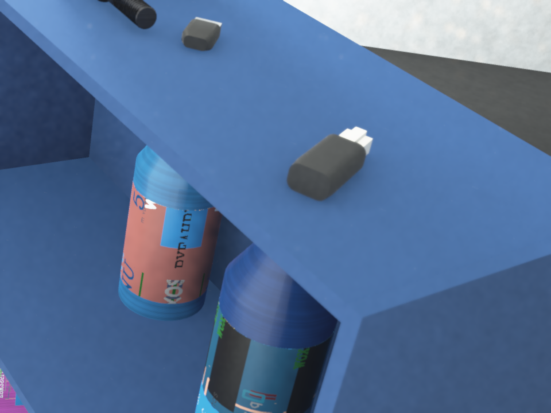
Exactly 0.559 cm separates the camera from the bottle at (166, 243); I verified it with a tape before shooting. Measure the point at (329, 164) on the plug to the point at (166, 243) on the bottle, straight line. 0.262m
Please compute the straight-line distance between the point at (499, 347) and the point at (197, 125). 0.149m
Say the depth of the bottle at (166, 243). It looks closer to 0.559m, so I'd double-check that 0.559 cm.
